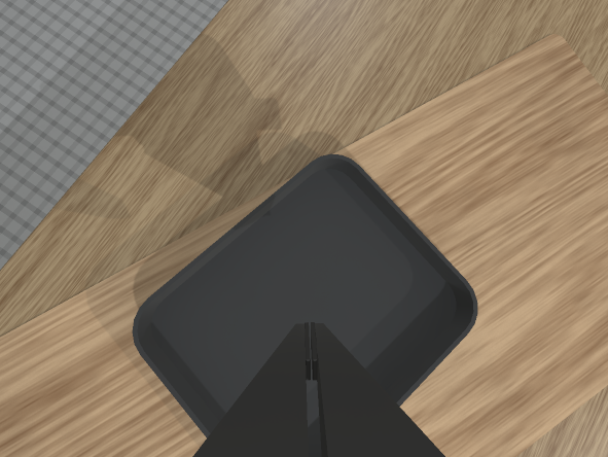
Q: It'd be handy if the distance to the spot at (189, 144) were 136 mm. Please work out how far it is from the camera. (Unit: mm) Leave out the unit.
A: 235
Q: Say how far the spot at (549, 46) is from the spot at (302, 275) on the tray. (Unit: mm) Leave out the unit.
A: 273
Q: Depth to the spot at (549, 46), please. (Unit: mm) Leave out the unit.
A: 267
